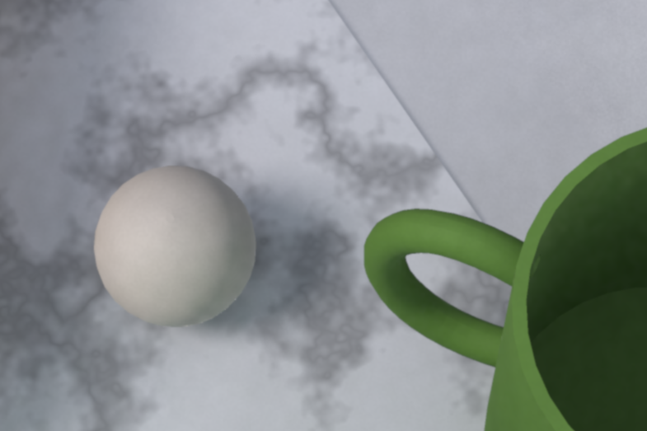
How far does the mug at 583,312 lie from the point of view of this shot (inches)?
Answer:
24.4 inches
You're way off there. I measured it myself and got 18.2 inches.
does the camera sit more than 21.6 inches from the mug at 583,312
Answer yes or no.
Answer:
no
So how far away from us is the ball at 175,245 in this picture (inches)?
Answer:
17.3 inches
